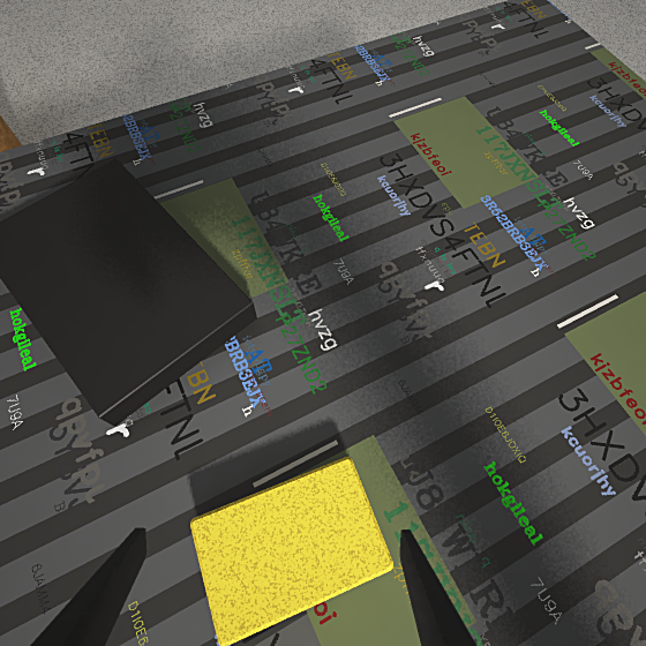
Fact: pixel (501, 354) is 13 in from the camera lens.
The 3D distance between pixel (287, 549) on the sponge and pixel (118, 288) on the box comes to 8.2 in.
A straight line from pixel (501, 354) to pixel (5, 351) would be 14.3 in long.
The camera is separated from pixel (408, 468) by 11.5 in.
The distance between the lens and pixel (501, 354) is 13 in.
